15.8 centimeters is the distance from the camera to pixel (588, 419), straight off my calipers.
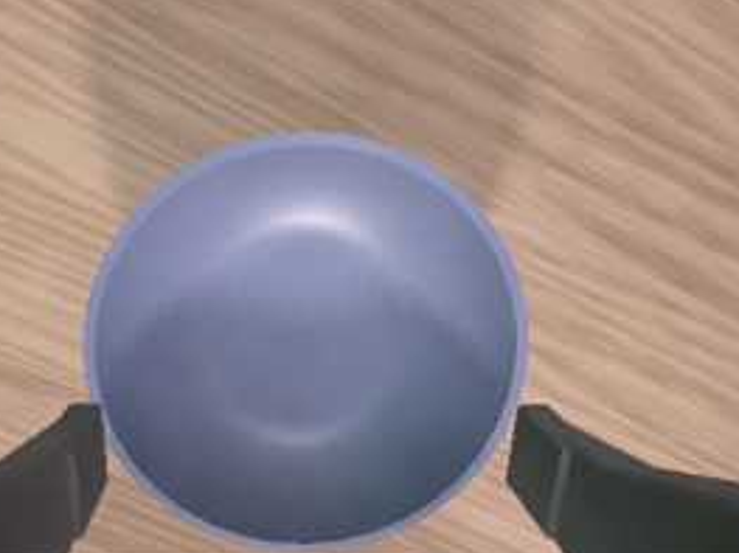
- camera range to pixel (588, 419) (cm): 15.8
